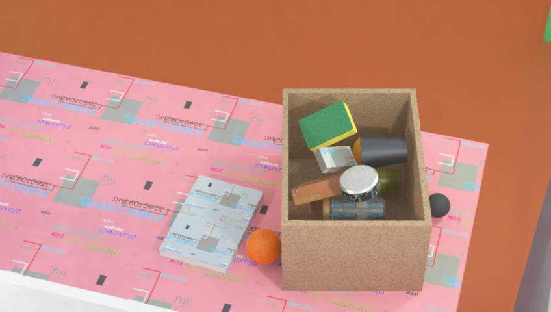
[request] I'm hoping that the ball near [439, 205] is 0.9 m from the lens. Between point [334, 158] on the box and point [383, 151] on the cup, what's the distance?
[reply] 0.11 m
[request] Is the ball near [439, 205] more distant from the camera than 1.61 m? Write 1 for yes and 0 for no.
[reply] 1
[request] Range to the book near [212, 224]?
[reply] 2.27 m
